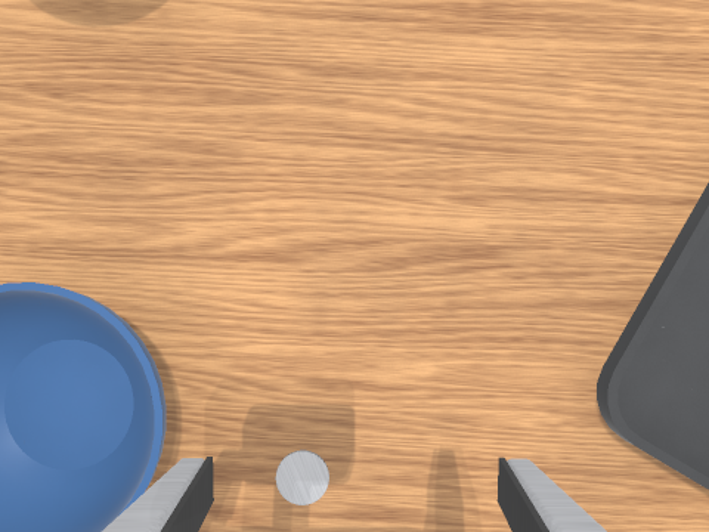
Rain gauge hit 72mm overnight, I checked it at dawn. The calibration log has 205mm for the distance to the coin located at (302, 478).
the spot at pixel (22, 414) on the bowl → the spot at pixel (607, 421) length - 222mm
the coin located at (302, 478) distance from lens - 205mm
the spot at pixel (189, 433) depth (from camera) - 208mm
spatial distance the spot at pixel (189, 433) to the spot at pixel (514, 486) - 134mm
